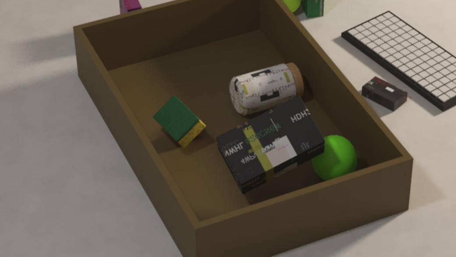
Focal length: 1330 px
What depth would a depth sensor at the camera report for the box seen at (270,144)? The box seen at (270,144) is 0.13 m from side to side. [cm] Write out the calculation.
True size ≈ 13.0 cm (from the question)
Endpoints: (257, 116), (285, 171)
Size in pixels = sqrt((285 - 257)^2 + (171 - 116)^2) = 62 px
Distance = focal length * true size / size in pixels = 1330 * 13.0 / 62 = 278.9 cm
